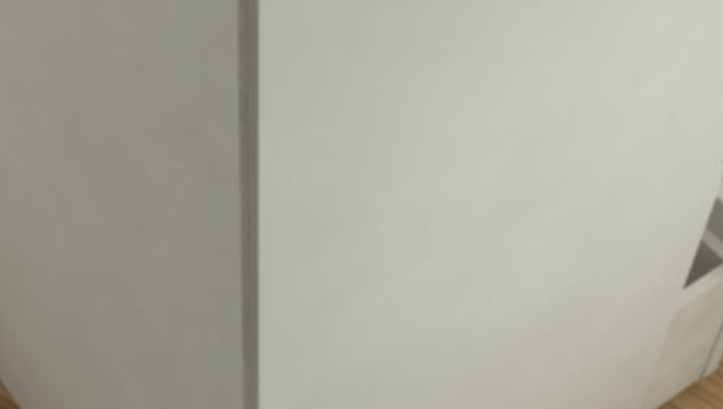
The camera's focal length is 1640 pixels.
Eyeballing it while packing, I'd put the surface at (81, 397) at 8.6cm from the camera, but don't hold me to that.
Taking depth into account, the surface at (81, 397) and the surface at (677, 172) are 32.9cm apart.
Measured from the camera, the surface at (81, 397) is 84.3cm away.
